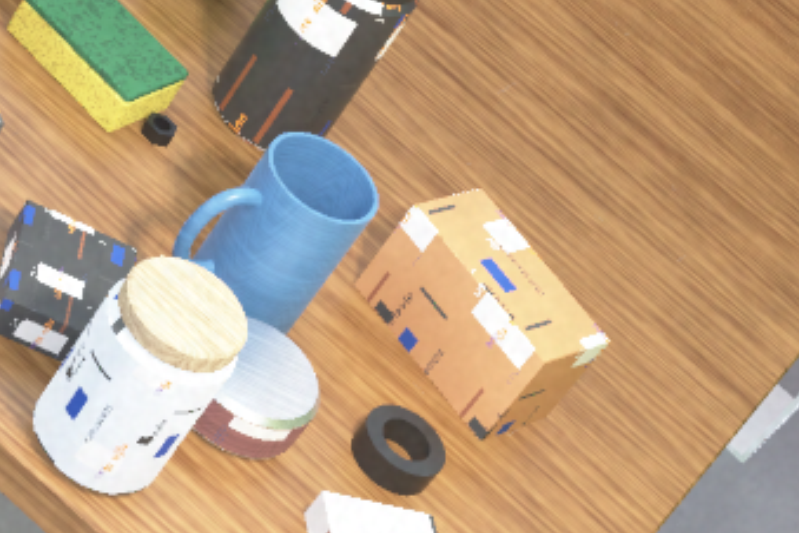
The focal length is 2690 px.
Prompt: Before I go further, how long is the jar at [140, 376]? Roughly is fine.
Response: Maybe 13 cm.

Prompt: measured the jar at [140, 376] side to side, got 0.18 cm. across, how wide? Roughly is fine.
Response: About 7 cm, going by the photo. Is 0.18 cm a typo?

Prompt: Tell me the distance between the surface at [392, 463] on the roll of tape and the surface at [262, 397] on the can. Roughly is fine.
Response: About 9 cm, straight-line.

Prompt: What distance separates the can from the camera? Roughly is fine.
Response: About 152 cm from the camera.

